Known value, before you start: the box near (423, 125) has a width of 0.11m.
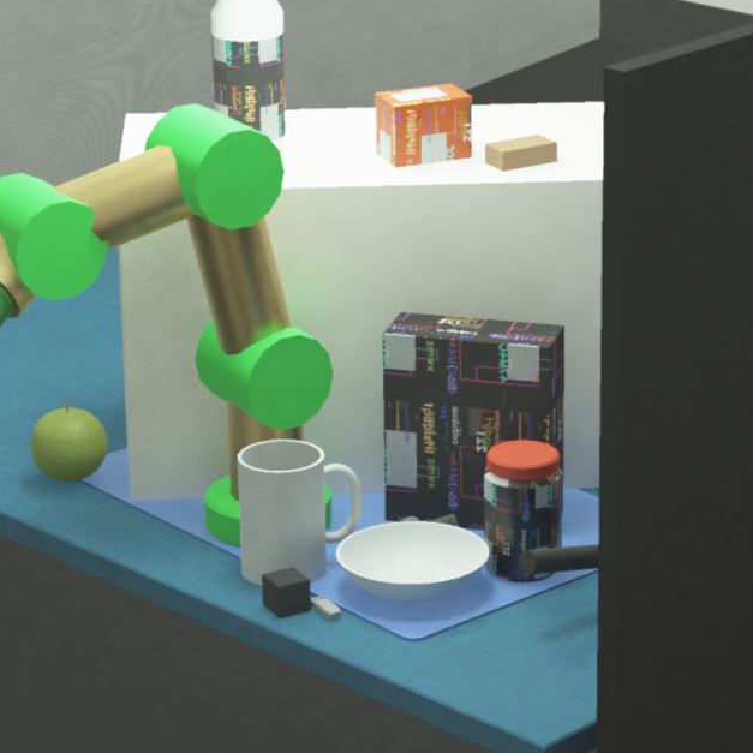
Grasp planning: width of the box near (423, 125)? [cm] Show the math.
True size = 11.0 cm (as stated)
There's nothing to calculate: the width is 11.0 cm.
